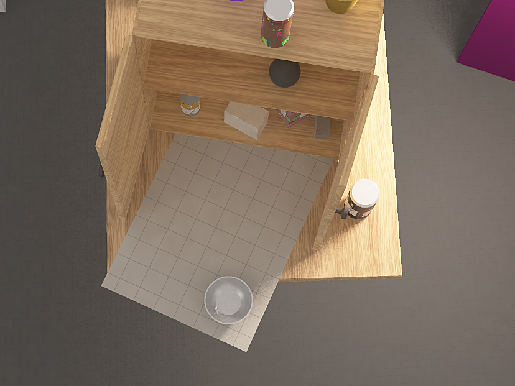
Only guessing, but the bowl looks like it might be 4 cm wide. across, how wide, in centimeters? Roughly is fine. It's about 11 cm across.
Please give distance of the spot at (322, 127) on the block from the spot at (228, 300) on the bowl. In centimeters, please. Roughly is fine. 46 cm
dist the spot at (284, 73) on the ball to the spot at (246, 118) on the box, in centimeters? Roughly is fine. ~27 cm
